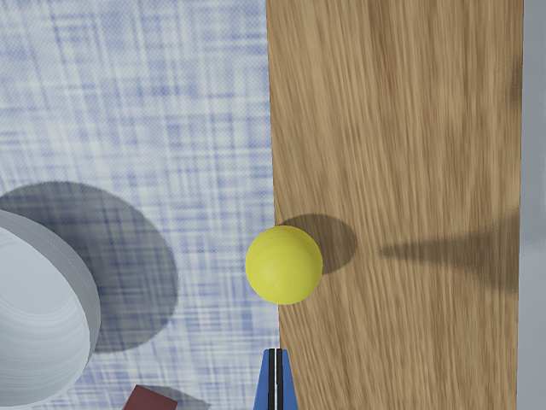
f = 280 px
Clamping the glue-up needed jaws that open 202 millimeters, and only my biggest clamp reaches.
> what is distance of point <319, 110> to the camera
177 millimeters.
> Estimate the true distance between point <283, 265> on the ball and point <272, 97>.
101 millimeters.
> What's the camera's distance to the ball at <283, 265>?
158 millimeters.
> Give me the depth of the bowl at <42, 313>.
221 millimeters.
